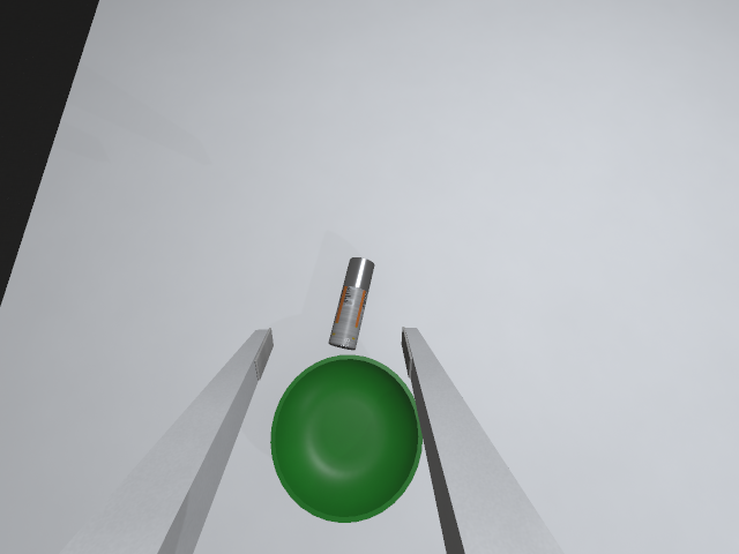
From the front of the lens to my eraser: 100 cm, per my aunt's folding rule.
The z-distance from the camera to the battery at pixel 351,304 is 24.2 cm.
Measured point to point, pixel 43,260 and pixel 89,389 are 12.4 cm apart.
